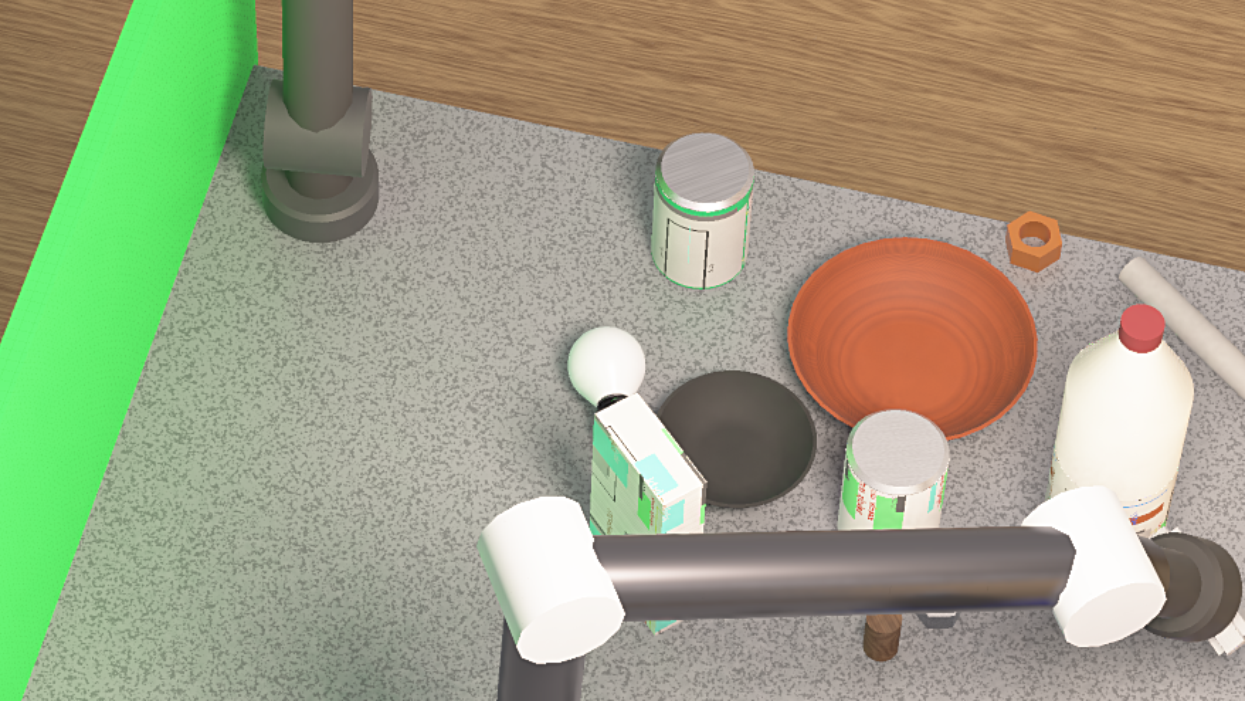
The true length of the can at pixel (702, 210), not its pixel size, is 0.12 m.
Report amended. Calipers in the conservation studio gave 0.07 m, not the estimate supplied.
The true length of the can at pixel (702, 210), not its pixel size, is 0.07 m.
